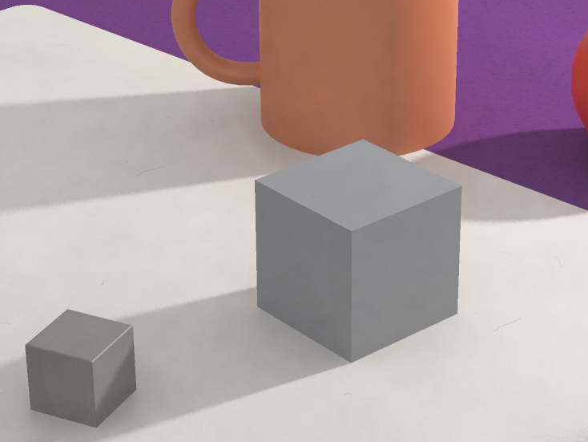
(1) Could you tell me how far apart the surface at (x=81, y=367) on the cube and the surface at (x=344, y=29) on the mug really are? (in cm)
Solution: 21.4 cm.
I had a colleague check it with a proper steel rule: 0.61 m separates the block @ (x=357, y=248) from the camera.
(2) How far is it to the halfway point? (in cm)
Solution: 30.5 cm.
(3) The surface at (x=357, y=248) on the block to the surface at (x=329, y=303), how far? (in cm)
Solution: 2.7 cm.
